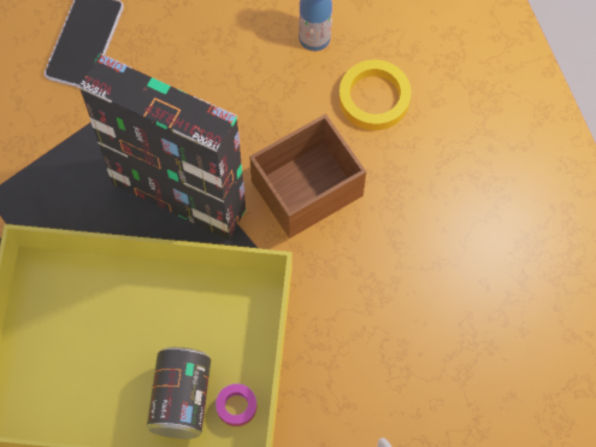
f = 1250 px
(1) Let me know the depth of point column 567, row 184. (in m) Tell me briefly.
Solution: Roughly 1.83 m.
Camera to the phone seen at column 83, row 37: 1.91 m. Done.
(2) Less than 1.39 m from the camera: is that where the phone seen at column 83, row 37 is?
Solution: No.
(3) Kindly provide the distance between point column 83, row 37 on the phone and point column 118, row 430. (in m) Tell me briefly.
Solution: I get 0.61 m.
